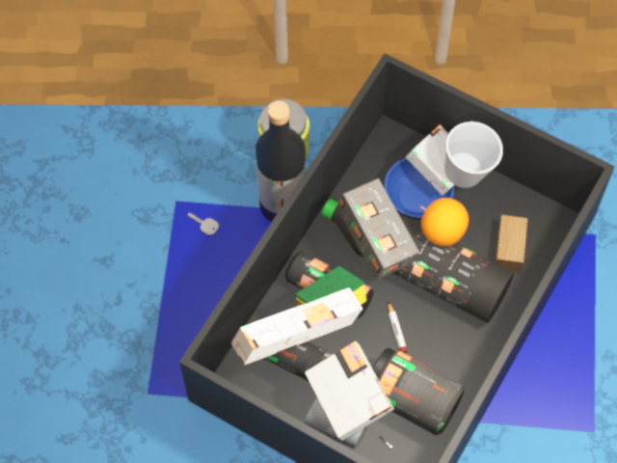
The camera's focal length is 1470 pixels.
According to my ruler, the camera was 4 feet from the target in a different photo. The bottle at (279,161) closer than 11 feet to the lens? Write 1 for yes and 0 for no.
1
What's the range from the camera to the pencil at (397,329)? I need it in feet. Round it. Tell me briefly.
7 feet, roughly.
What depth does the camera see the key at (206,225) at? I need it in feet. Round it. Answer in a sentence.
The camera is 8 feet from the key at (206,225).
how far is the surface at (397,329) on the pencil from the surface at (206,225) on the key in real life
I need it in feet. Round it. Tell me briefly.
Roughly 1 foot.
